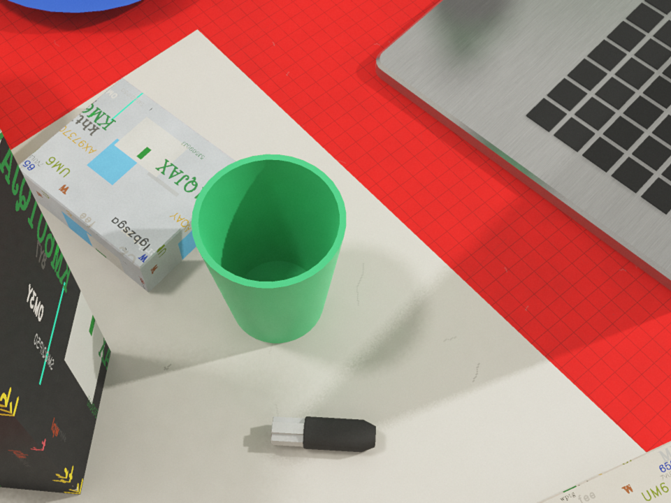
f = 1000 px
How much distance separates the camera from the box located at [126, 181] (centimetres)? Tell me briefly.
The depth is 50.7 cm.
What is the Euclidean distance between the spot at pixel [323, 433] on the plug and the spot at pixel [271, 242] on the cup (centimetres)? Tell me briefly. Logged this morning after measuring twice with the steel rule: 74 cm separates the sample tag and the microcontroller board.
roughly 10 cm
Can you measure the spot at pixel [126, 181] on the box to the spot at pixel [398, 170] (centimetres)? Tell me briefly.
About 14.5 cm, straight-line.
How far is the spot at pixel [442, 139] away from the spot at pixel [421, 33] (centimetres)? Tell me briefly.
Close to 6.7 cm.
